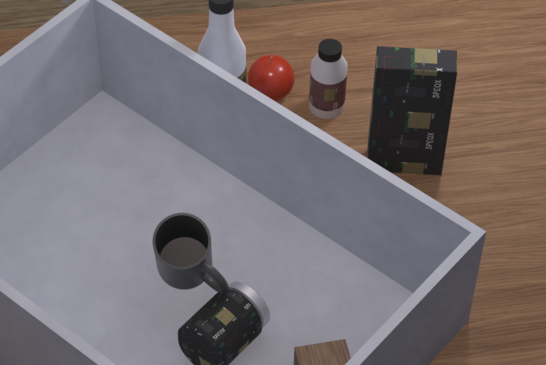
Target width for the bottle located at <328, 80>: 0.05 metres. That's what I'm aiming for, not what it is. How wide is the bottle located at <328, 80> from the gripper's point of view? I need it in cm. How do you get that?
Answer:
Distance ≈ 194.6 cm
Edge pixels: (310, 77), (346, 79)
Apparent size = √((346 − 310)² + (79 − 77)²) = 36 px
Focal length ≈ 1510 px
Actual size = distance × apparent size ÷ focal length = 194.6 × 36 ÷ 1510 = 4.6 cm
